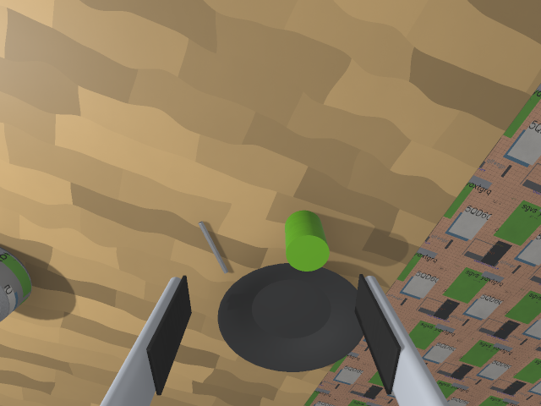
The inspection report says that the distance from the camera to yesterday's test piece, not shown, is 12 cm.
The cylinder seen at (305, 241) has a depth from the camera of 20.8 cm.
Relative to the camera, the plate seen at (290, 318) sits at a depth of 29.4 cm.
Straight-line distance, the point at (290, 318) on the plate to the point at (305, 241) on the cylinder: 12.9 cm.
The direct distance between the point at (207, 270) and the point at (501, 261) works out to 115.6 cm.
